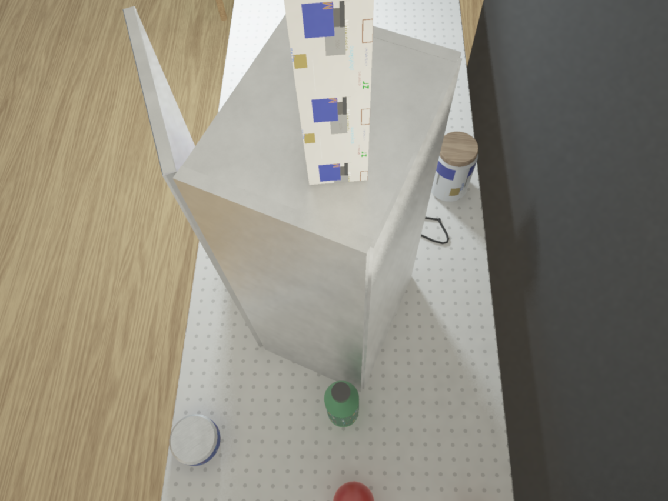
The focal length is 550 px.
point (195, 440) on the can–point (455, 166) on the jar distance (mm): 702
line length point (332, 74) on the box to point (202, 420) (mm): 766
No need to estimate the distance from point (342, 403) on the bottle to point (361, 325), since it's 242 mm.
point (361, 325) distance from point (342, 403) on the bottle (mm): 242
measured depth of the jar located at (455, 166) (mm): 1045
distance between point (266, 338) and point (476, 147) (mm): 532
